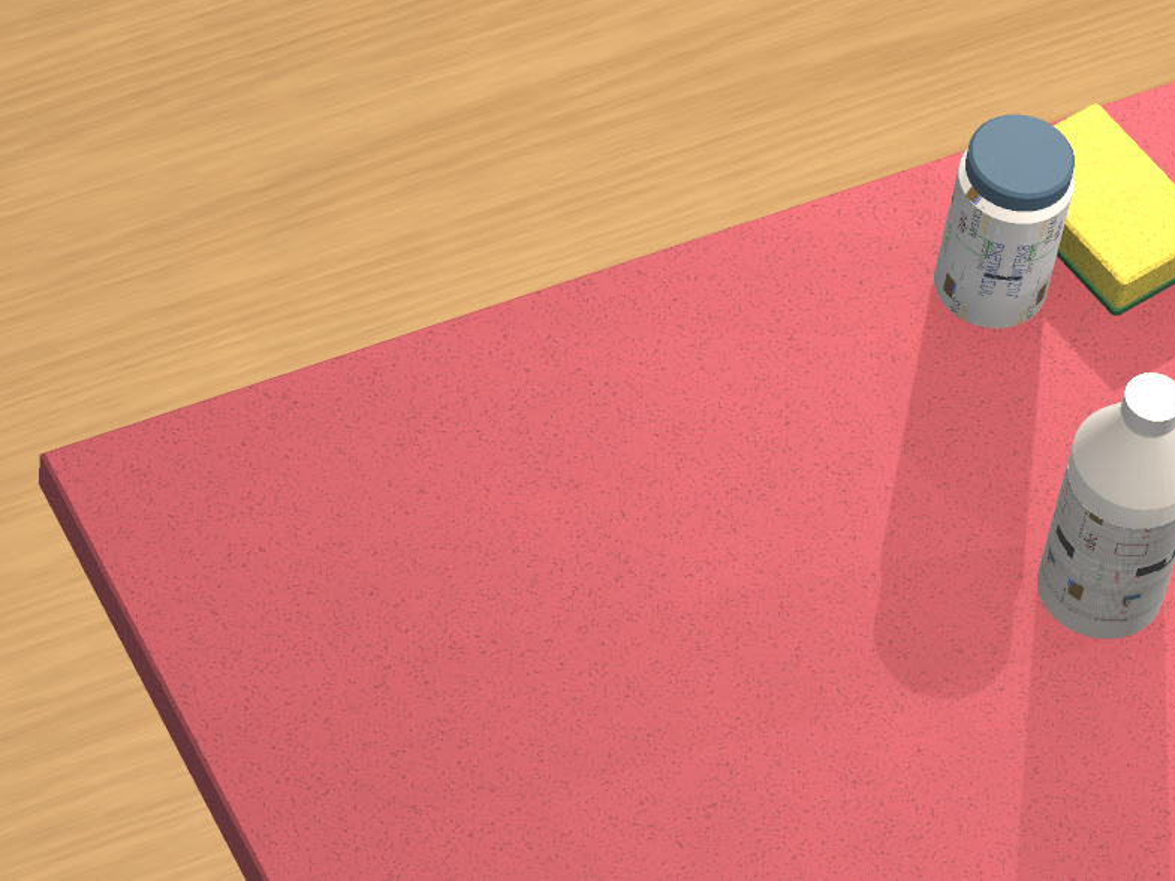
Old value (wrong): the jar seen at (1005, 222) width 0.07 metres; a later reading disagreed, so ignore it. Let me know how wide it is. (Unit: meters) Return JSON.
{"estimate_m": 0.06}
